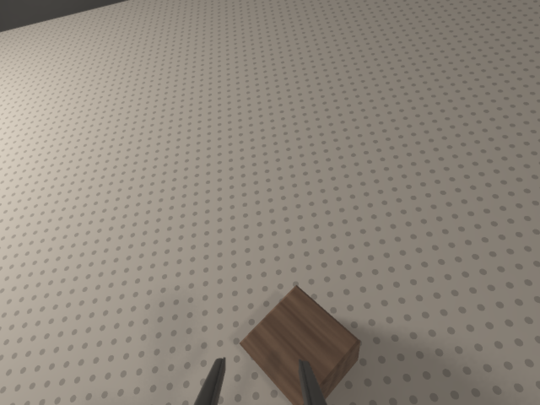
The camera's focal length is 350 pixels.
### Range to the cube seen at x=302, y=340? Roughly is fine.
Around 8 inches

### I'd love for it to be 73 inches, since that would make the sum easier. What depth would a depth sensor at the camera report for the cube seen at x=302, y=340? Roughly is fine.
Around 8 inches

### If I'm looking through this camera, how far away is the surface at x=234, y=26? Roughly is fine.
Around 21 inches

